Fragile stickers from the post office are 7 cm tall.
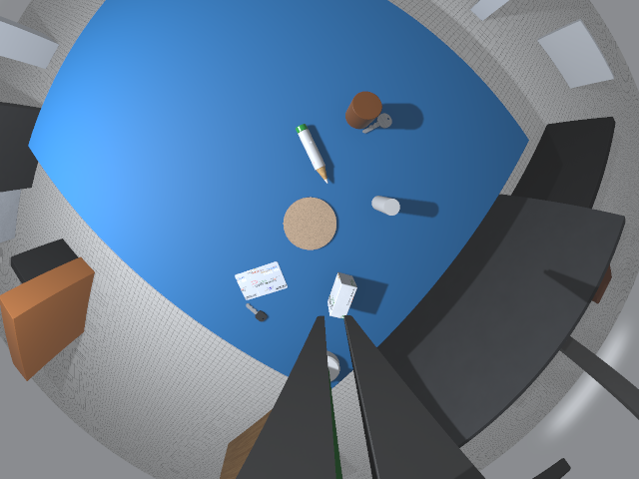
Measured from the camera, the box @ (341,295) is 39.7 cm away.
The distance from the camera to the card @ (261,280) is 44.2 cm.
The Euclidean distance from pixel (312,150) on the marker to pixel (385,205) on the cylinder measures 14.4 cm.
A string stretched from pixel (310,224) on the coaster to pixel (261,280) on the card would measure 13.7 cm.
